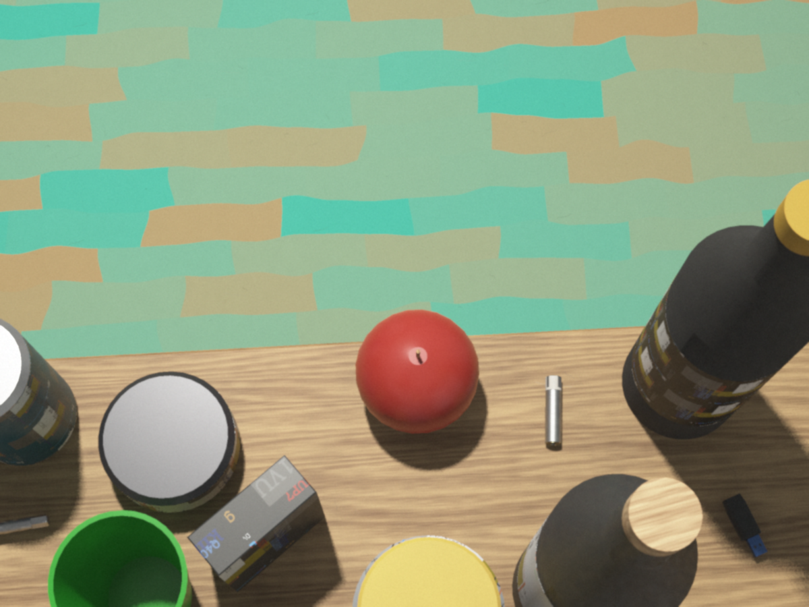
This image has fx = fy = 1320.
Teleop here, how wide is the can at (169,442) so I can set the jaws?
0.088 m.
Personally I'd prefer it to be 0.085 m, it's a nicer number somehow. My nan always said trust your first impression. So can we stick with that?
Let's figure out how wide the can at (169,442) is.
0.088 m.
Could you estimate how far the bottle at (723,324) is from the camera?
0.664 m.
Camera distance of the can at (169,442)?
0.816 m.
